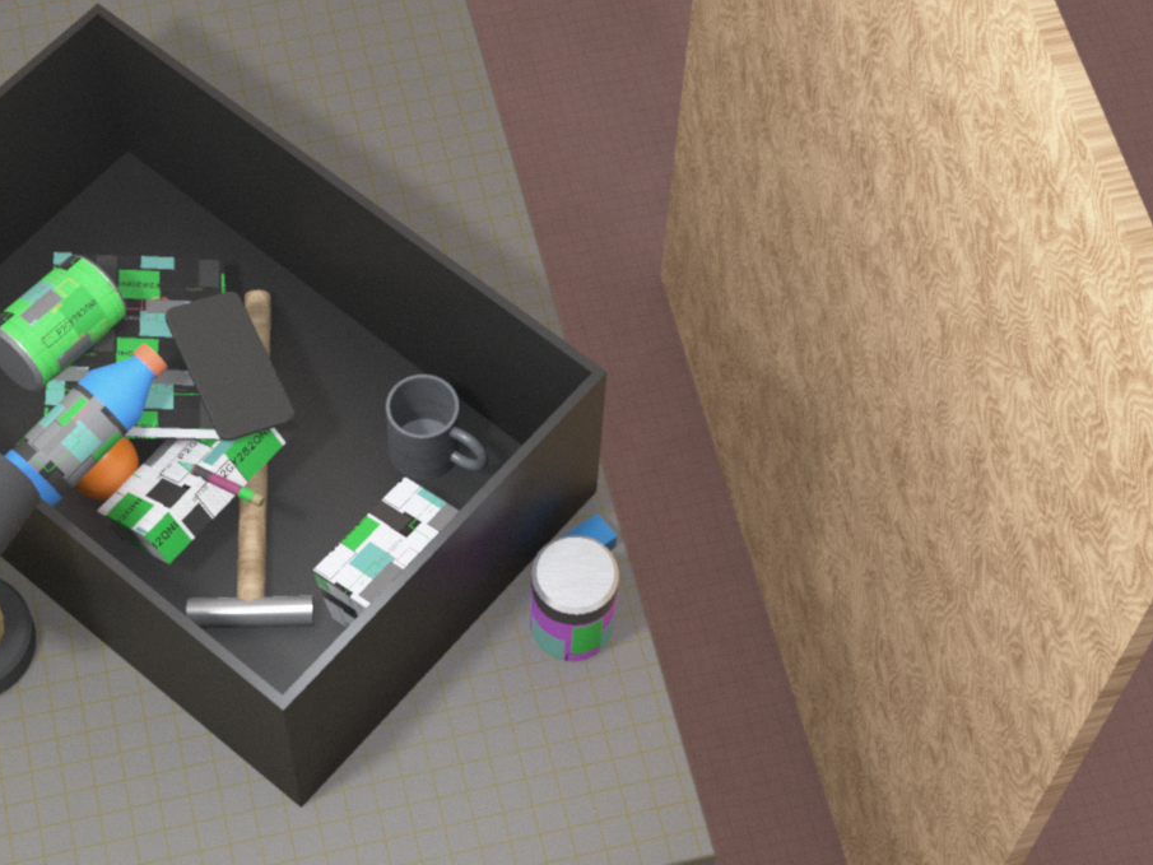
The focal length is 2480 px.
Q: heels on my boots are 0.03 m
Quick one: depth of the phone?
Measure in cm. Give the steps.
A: Real span: about 6.9 cm
Edges: (194, 381), (263, 350)
Span in pixels = sqrt((263 - 194)^2 + (381 - 350)^2) = 76 px
Distance from the camera = focal length * real span / span in pixels = 2480 * 6.9 / 76 = 225.2 cm
